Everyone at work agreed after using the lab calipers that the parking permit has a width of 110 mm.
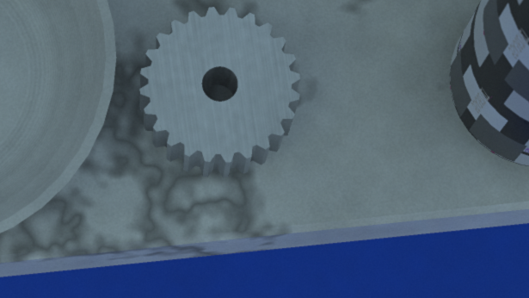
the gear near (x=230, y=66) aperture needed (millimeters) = 45
